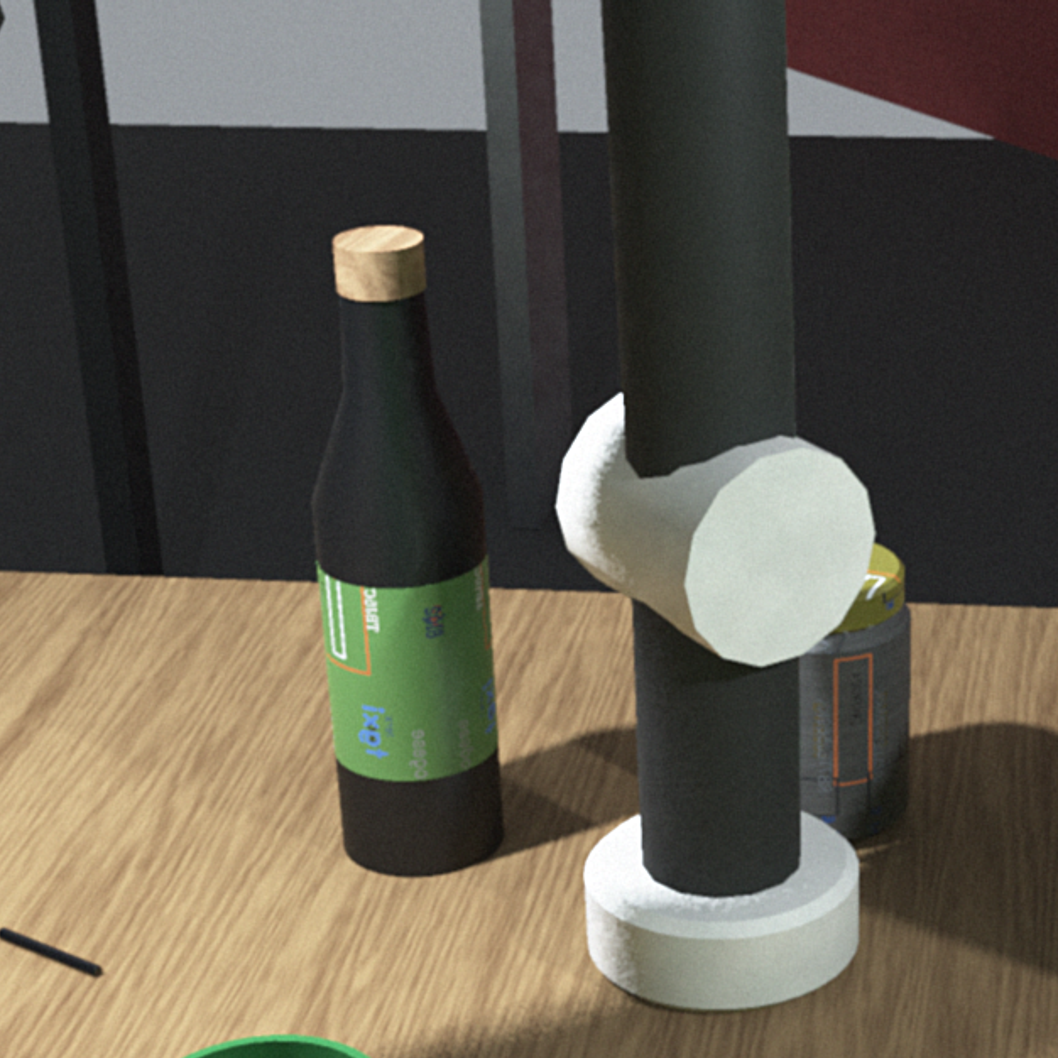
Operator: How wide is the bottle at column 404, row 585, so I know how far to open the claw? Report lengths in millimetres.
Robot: Approximately 58mm
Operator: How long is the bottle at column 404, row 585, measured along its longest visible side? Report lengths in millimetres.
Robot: Approximately 236mm
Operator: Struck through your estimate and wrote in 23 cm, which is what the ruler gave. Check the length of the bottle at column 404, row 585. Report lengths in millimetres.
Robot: 230mm
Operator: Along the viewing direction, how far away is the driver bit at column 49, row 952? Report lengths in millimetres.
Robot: Approximately 915mm
